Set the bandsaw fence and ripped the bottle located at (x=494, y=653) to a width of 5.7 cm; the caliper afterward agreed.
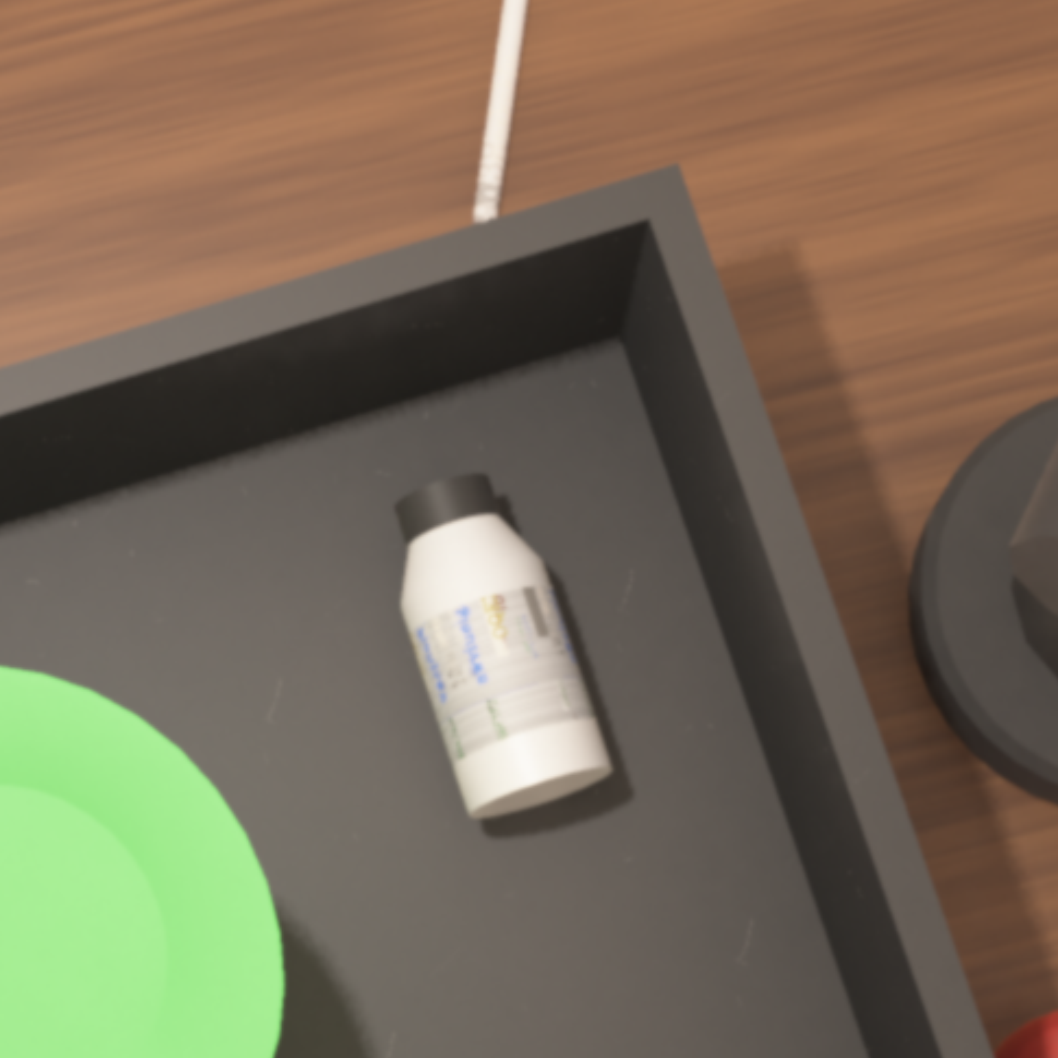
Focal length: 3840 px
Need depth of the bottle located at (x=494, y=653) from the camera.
Approx. 146 cm
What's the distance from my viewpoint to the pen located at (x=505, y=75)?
Approx. 156.6 cm
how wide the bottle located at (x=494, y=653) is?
5.7 cm
